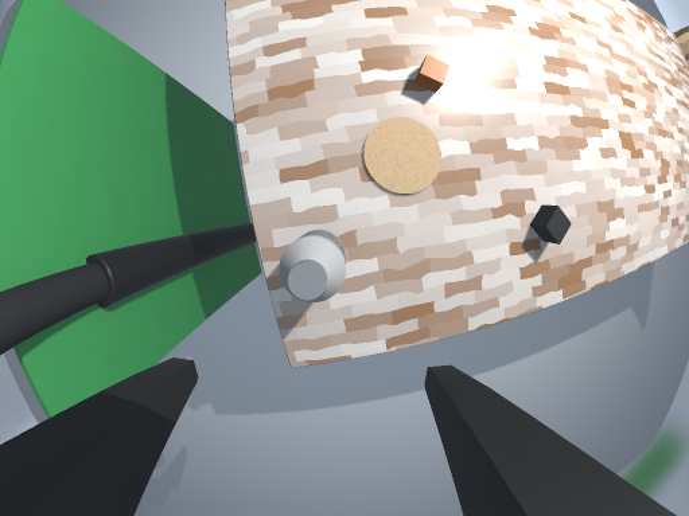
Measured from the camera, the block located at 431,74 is 11 inches away.
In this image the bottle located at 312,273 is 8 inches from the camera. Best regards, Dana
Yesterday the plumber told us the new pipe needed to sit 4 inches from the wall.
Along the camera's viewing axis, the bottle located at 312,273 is 8 inches out.
